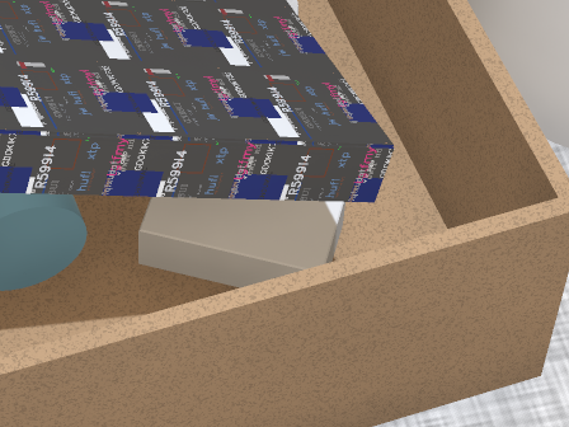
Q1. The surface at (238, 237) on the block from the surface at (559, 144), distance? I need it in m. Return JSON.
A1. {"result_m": 0.172}

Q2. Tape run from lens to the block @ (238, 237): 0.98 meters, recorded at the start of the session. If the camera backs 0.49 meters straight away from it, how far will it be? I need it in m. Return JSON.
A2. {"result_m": 1.47}

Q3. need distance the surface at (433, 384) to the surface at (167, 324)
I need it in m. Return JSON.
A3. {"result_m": 0.155}

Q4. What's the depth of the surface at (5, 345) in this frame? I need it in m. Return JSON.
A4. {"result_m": 0.971}

